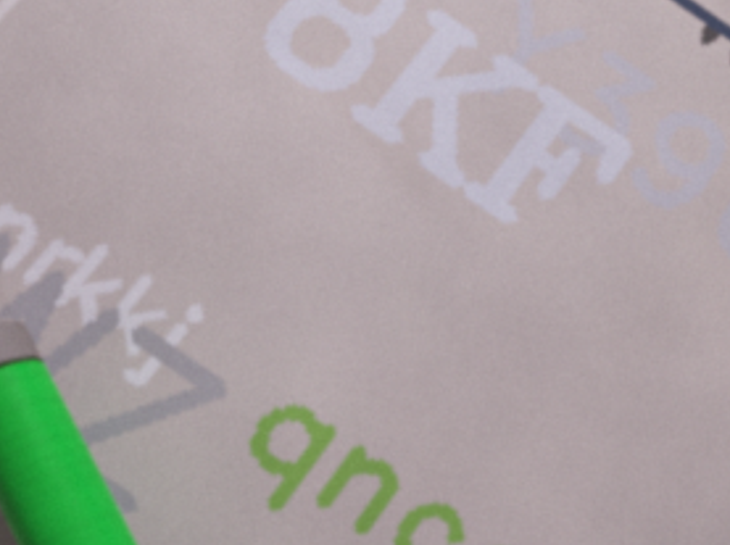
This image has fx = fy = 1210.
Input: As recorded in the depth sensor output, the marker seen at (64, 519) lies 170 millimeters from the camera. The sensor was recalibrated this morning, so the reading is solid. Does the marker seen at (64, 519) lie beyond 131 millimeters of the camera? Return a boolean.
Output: True
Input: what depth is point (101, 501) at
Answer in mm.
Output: Along the camera's viewing axis, point (101, 501) is 174 millimeters out.
